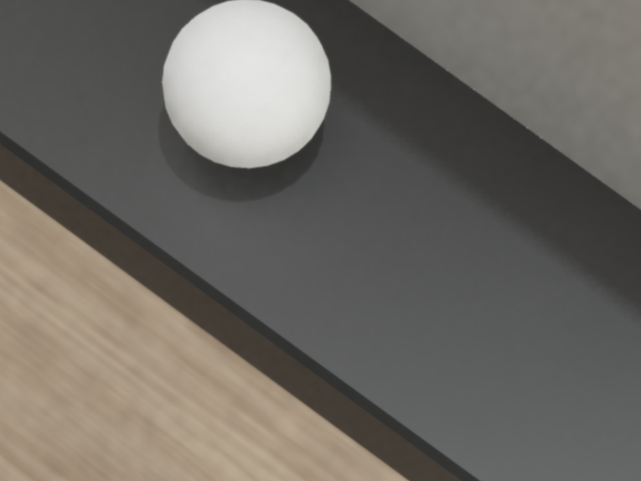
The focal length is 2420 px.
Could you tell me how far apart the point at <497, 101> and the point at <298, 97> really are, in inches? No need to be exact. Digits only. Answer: 2
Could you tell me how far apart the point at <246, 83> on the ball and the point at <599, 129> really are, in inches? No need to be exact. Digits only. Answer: 3
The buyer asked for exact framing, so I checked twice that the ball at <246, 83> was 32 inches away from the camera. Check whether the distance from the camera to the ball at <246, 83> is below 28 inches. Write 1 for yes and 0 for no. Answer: 0
